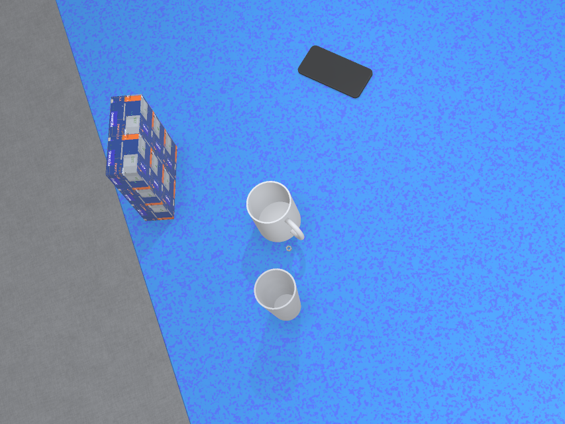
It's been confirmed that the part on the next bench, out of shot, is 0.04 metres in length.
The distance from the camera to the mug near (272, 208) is 2.1 metres.
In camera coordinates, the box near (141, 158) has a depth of 2 metres.
